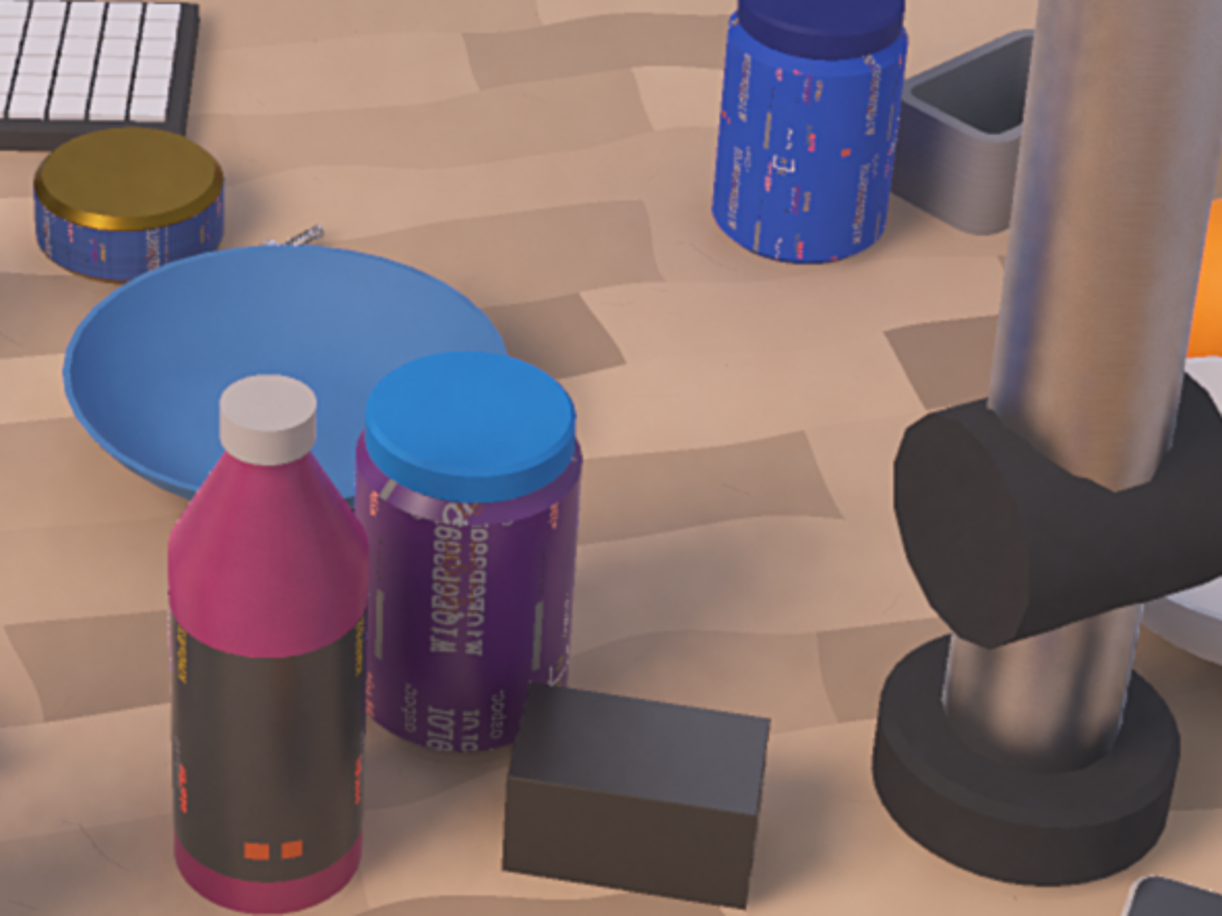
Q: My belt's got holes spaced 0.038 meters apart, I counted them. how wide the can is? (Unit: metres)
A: ~0.083 meters.
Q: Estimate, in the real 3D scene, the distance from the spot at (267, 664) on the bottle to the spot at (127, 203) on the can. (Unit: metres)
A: ~0.406 meters.
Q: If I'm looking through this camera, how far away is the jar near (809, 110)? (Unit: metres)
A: ~1.318 meters.
